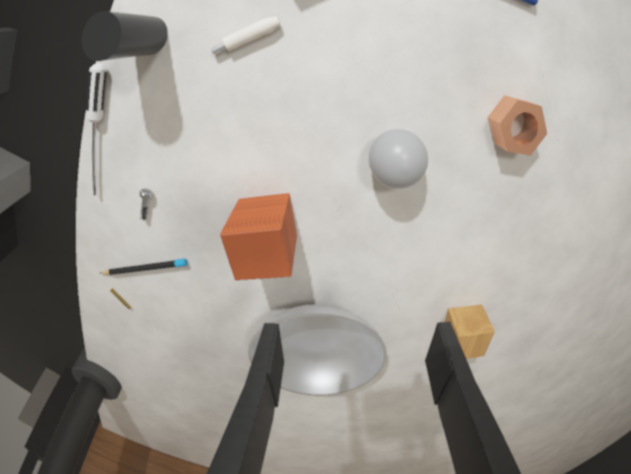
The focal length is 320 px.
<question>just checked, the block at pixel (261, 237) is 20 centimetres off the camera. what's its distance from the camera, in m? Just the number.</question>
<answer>0.2</answer>
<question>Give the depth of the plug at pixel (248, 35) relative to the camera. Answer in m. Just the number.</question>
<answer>0.173</answer>
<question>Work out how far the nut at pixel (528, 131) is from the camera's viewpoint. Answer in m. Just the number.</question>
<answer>0.198</answer>
